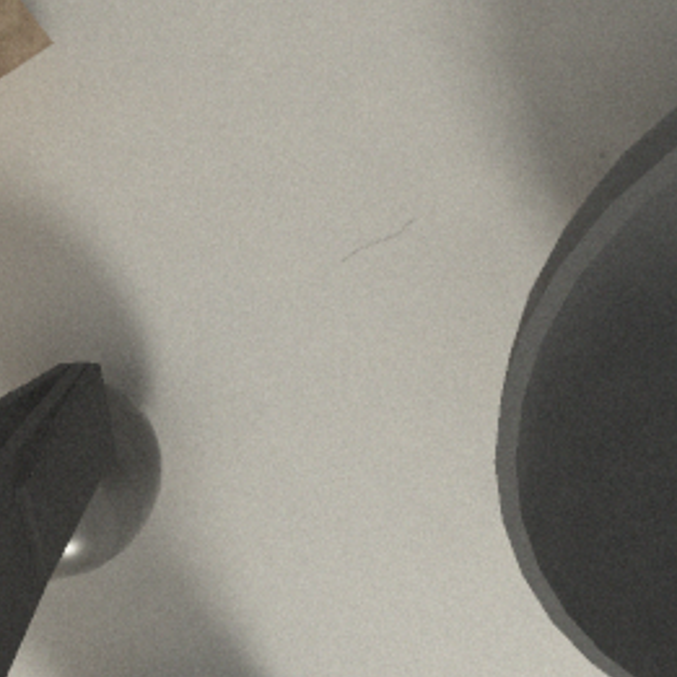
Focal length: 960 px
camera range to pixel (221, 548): 24.2 cm
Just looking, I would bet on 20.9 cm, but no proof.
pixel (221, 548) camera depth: 24.2 cm
